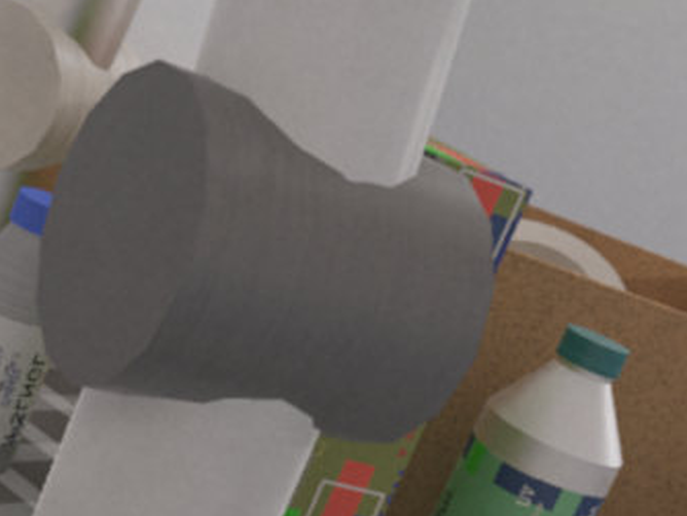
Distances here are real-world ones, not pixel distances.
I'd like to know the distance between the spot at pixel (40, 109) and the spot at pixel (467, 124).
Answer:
3376 millimeters.
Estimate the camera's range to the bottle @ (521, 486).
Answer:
603 millimeters.
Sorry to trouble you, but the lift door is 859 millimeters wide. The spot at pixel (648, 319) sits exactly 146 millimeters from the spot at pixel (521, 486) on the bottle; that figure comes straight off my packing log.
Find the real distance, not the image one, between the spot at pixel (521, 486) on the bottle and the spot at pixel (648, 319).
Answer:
146 millimeters.
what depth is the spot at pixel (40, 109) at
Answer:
746 millimeters.
